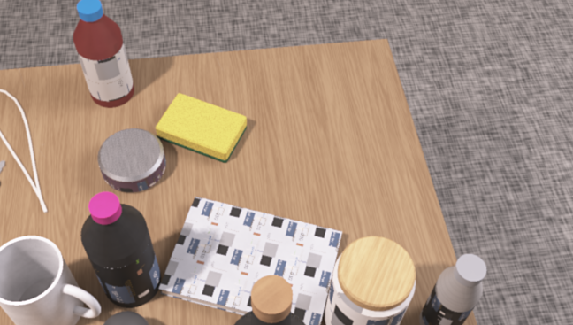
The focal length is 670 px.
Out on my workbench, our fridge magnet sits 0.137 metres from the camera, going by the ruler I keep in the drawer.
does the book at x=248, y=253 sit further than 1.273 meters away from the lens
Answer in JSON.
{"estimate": false}
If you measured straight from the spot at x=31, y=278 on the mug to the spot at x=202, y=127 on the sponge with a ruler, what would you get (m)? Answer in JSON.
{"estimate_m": 0.288}
